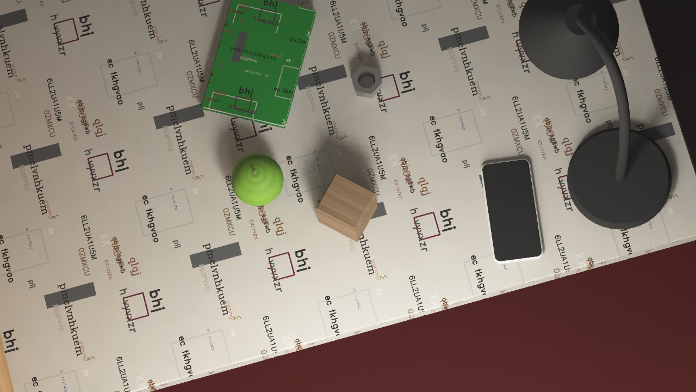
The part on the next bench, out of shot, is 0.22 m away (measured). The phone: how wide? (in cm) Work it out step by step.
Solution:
Depth: about 317.7 cm
Opposite edges: (487, 214), (536, 207)
Size in the image = sqrt((536 - 487)^2 + (214 - 207)^2) = 49 px
Focal length: about 2320 px
True size = depth * size in the image / focal length = 317.7 * 49 / 2320 = 6.7 cm
